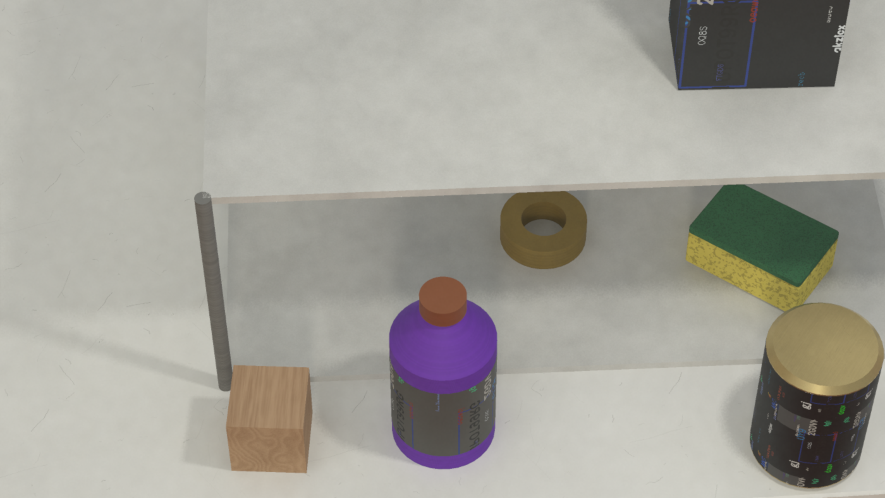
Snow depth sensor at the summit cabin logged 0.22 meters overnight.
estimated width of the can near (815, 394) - 0.07 meters
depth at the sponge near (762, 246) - 1.56 meters
